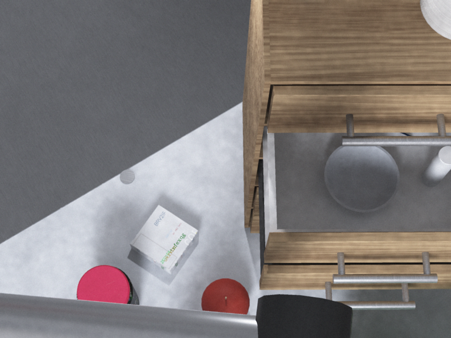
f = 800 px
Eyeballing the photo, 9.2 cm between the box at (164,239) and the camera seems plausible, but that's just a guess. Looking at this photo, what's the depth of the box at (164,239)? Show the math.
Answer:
True span ≈ 8.3 cm
Edge pixels: (143, 225), (185, 253)
Span in the image = √((185 − 143)² + (253 − 225)²) = 50 px
Depth = focal length × true span / span in the image = 800 × 8.3 / 50 = 132.8 cm
